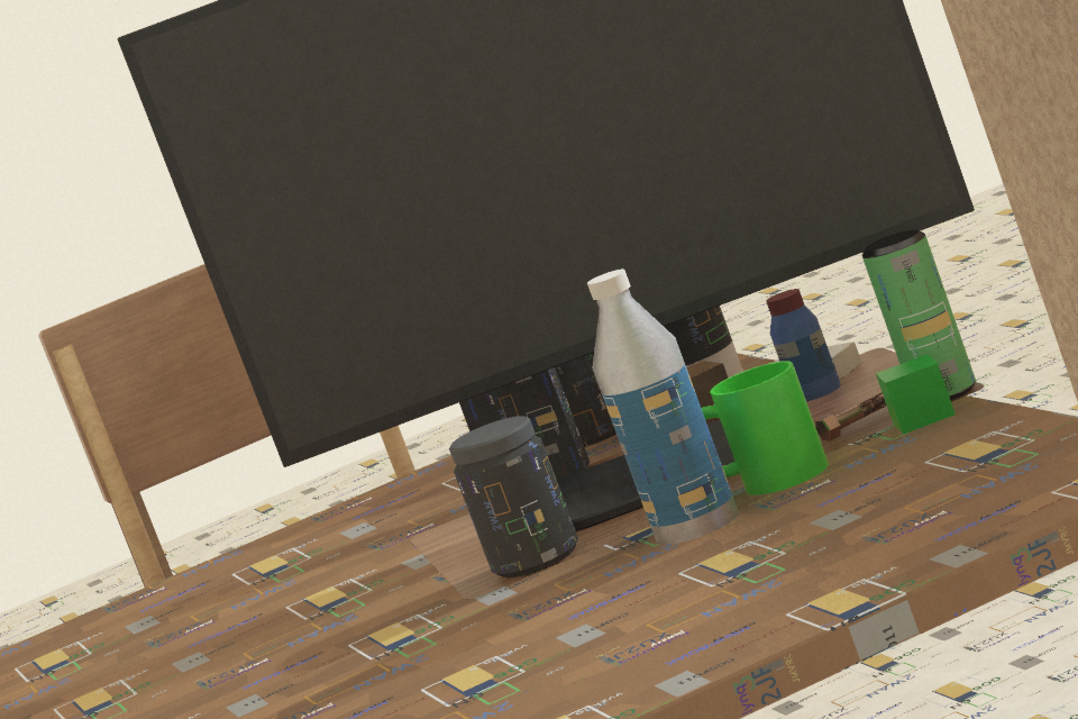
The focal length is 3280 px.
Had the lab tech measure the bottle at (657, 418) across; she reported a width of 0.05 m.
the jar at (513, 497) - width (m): 0.05
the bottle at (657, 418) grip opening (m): 0.05
